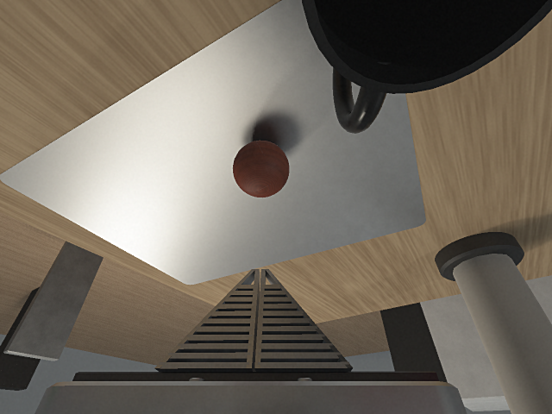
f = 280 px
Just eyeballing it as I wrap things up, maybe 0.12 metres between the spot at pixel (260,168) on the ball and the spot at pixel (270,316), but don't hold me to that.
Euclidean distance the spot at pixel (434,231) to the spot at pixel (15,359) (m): 2.86
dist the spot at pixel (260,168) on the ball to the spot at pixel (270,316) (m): 0.1
